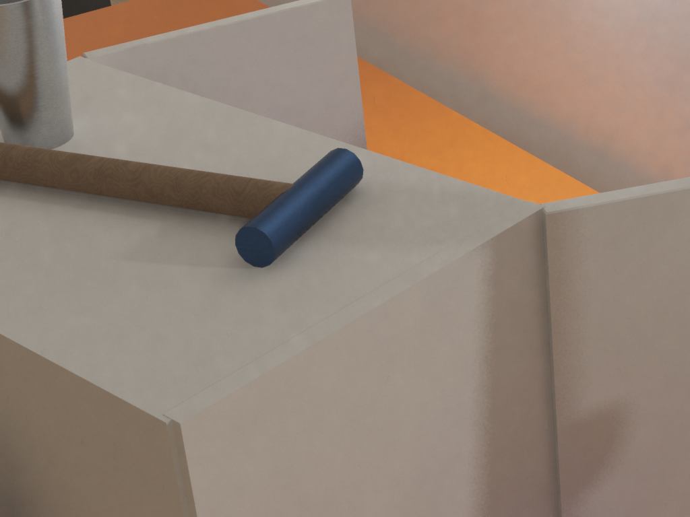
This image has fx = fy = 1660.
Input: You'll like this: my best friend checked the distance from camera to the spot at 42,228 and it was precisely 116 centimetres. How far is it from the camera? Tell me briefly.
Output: According to the information above, 116 centimetres.
